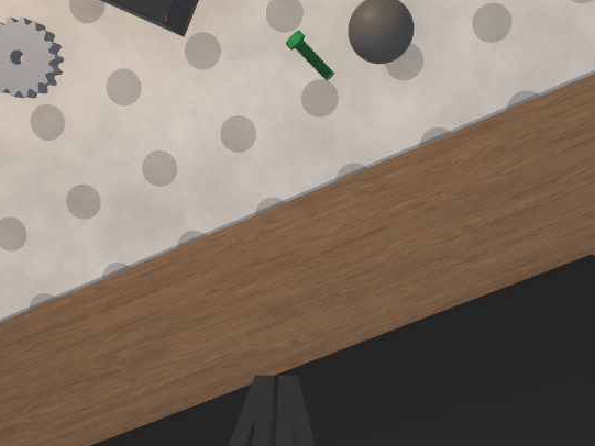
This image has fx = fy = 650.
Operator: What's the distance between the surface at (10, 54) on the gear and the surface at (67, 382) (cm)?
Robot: 97.9 cm
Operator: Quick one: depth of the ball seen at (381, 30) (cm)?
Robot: 37.7 cm
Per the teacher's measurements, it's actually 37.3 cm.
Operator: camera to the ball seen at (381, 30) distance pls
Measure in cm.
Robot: 37.3 cm
